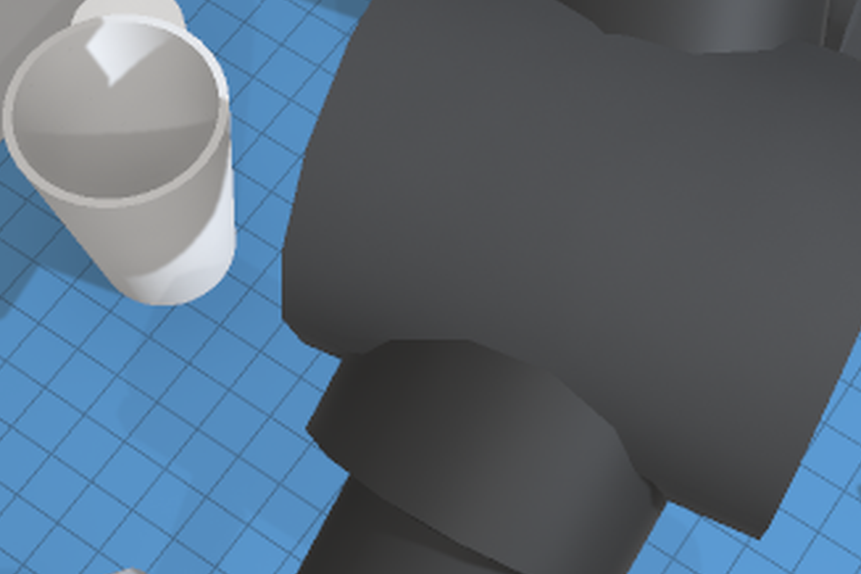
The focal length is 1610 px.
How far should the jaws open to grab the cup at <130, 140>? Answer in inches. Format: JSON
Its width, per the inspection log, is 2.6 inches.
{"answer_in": 2.6}
